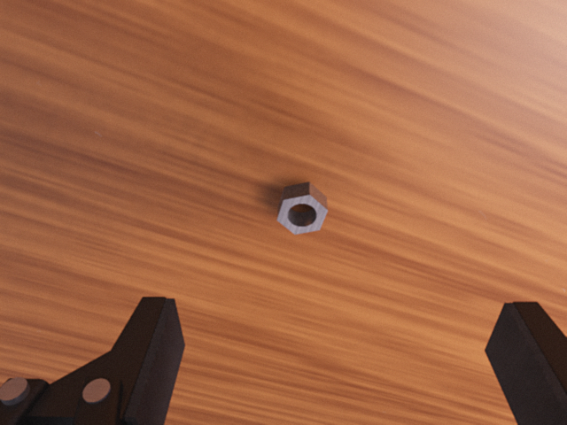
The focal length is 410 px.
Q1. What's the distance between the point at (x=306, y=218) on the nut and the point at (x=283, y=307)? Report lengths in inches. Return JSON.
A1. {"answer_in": 2.2}

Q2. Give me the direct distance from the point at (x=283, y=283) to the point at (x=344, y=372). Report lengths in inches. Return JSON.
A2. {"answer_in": 3}

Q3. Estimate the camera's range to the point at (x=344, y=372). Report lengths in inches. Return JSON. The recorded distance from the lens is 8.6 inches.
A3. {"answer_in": 8.6}

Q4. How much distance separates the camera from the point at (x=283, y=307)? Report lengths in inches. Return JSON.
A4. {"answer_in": 7.4}

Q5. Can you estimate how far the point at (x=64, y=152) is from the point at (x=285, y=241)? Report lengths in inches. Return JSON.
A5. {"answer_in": 3.4}

